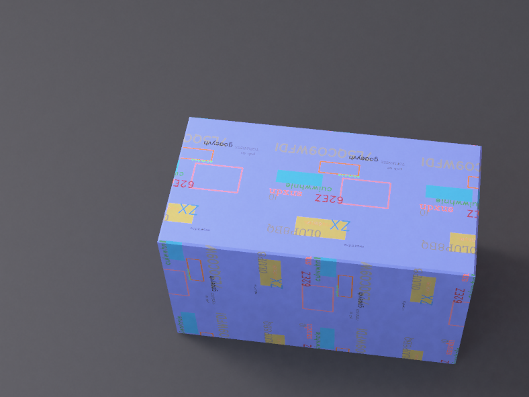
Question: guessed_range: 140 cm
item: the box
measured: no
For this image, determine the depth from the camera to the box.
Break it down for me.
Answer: True span ~ 12.1 cm
Edge pixels: (161, 224), (476, 255)
Apparent span = sqrt((476 - 161)**2 + (255 - 224)**2) = 317 px
Focal length ~ 1060 px
Depth = focal length * true span / apparent span = 1060 * 12.1 / 317 = 40.5 cm
